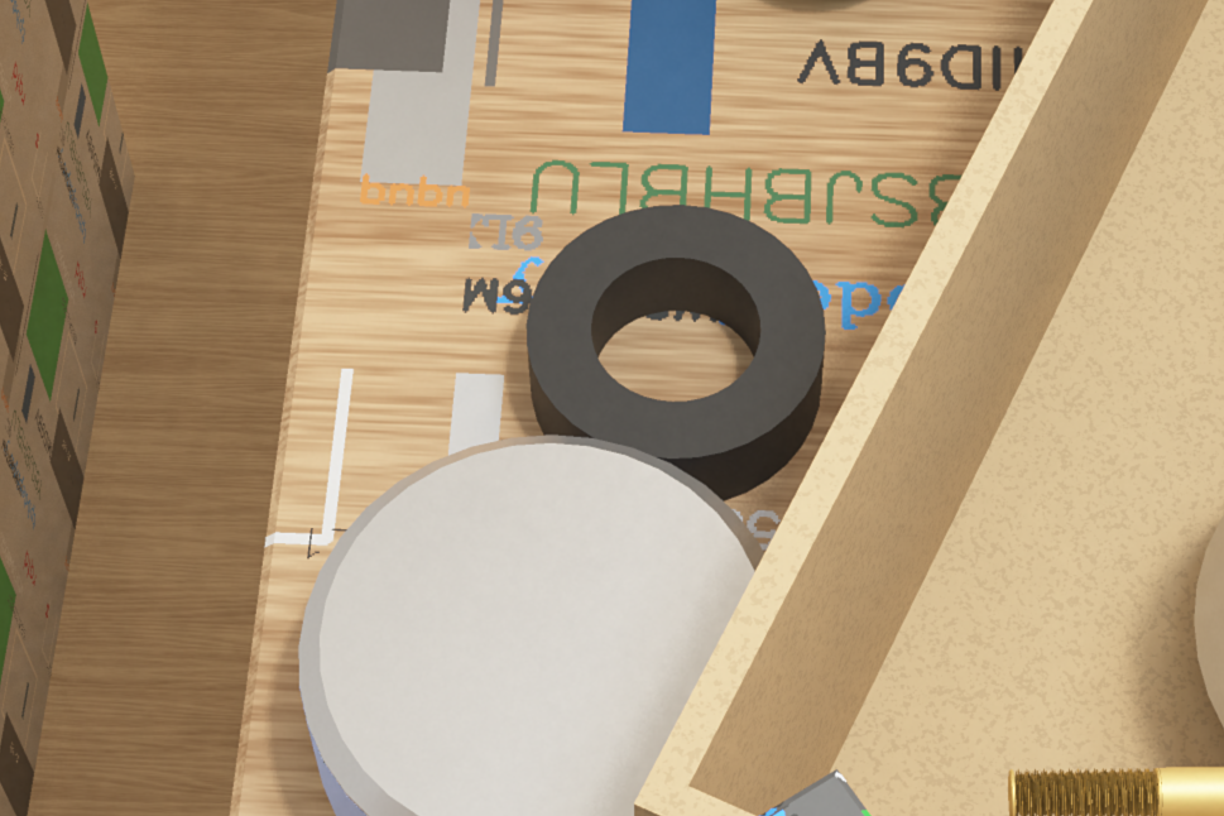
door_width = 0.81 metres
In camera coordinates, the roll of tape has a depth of 0.58 metres.
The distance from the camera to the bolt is 0.45 metres.
